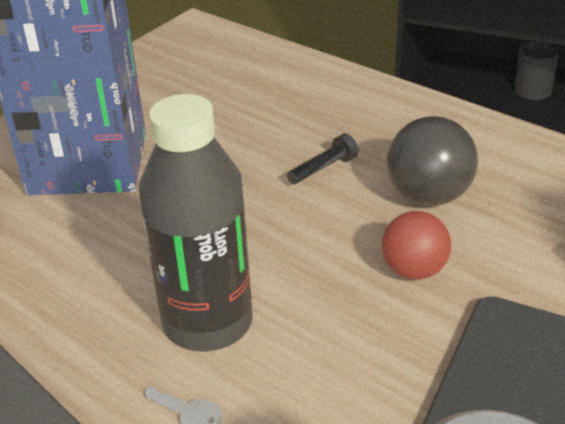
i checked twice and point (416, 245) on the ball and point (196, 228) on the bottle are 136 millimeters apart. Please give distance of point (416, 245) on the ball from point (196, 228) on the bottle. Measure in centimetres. Measured point to point, point (416, 245) on the ball and point (196, 228) on the bottle are 13.6 cm apart.
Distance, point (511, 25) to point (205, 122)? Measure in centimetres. Between point (511, 25) and point (205, 122), the distance is 124.2 cm.
